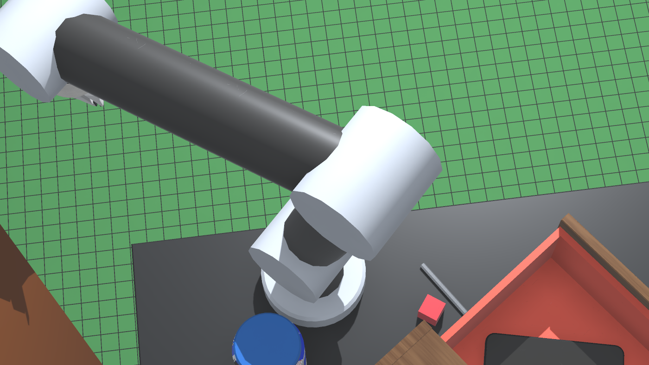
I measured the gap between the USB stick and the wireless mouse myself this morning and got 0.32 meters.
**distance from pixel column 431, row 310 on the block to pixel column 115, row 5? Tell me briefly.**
That's roughly 1.35 meters.

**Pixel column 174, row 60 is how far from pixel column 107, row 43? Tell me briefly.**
Approximately 0.07 meters.

